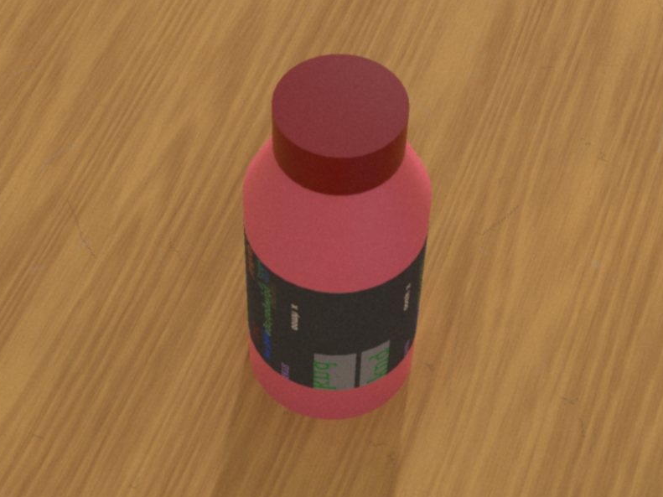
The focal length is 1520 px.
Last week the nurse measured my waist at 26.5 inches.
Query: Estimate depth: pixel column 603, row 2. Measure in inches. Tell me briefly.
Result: Roughly 19.3 inches.
